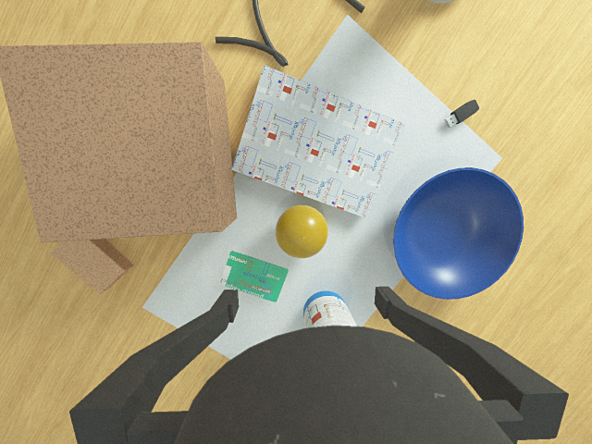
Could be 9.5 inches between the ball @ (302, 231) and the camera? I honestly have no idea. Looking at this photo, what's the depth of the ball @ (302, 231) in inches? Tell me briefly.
10.6 inches.
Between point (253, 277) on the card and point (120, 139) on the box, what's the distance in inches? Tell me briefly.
8.7 inches or so.
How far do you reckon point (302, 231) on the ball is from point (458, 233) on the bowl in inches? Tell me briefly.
About 9.5 inches.
